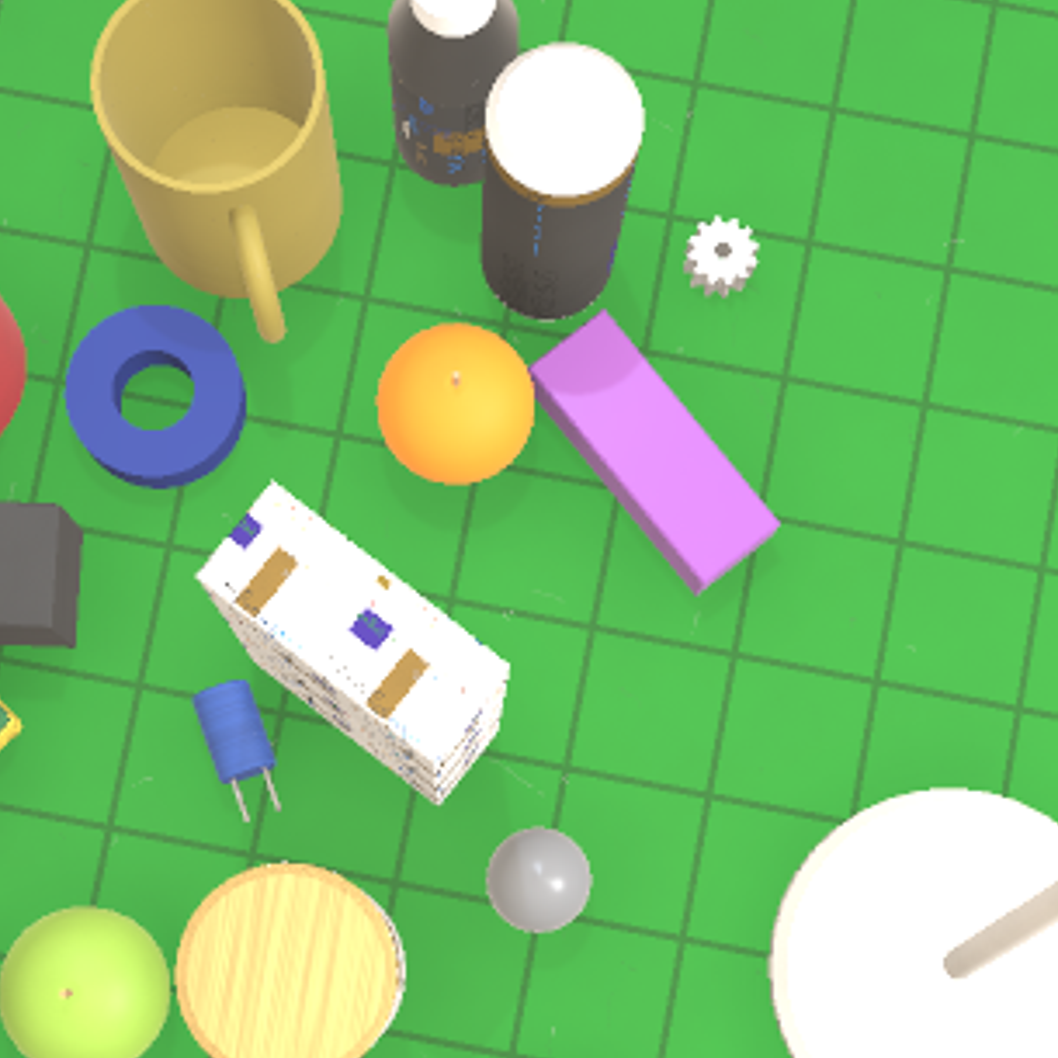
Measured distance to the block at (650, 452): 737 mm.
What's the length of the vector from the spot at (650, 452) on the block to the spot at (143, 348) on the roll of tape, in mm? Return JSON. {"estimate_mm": 201}
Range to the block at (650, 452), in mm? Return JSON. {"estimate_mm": 737}
